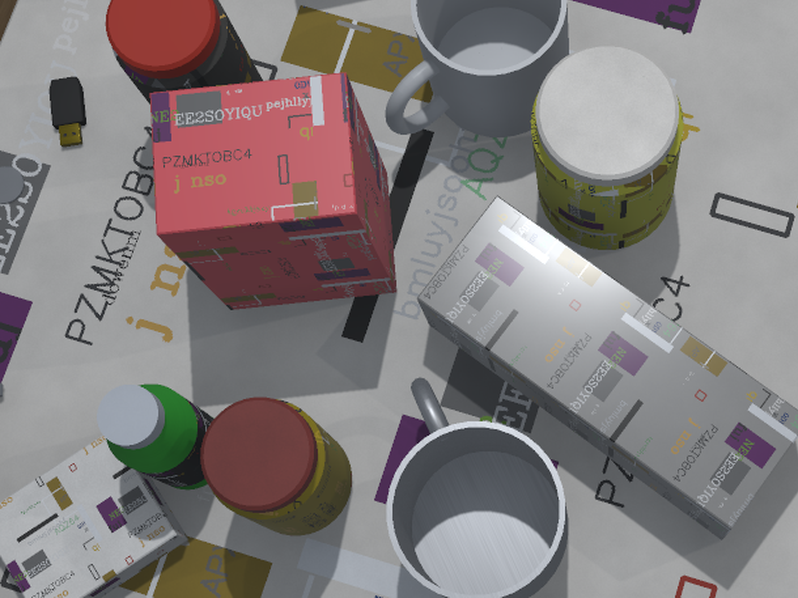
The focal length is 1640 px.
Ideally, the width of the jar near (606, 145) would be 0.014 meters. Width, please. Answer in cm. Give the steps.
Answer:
Depth ≈ 83.5 cm
Endpoints: (533, 147), (679, 147)
Size in pixels = 679 - 533 = 146 px
Physical size = depth * size in pixels / focal length = 83.5 * 146 / 1640 = 7.4 cm
